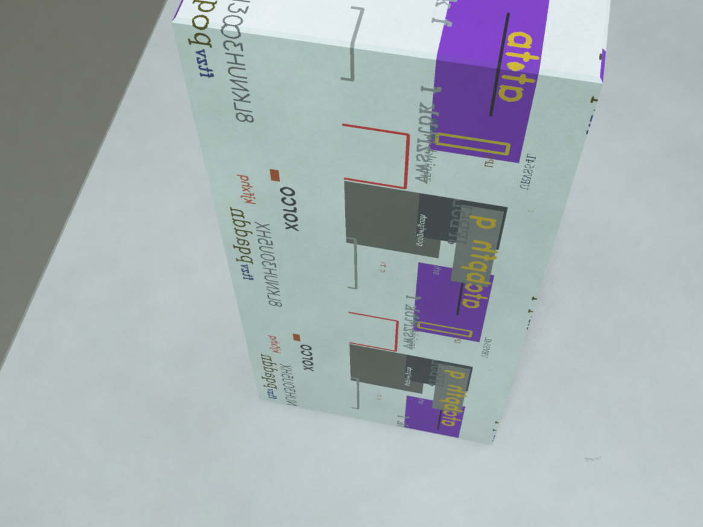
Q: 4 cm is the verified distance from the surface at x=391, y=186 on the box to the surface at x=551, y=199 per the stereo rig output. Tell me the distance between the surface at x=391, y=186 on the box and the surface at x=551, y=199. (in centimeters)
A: It comes to 4 cm.
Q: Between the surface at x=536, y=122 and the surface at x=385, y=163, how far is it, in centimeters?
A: It comes to 4 cm.
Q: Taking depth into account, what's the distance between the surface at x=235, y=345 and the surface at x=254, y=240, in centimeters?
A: It comes to 12.1 cm.
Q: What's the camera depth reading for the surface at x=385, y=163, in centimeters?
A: The depth is 22.5 cm.
